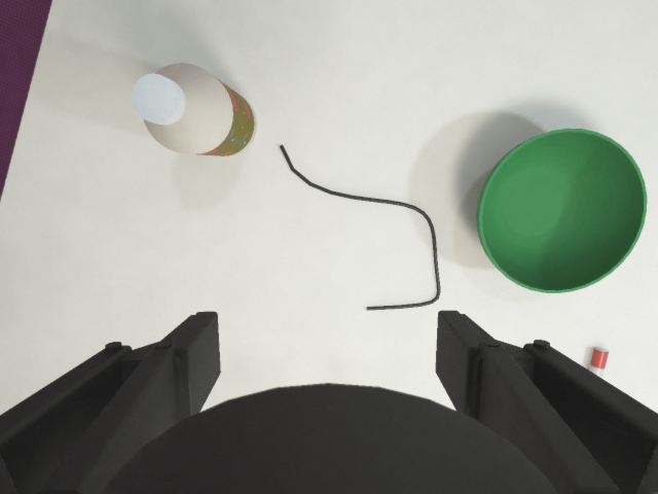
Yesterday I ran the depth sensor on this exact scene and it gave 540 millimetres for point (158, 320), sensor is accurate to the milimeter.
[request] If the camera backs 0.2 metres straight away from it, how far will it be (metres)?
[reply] 0.74 metres
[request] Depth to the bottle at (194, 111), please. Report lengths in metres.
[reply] about 0.328 metres
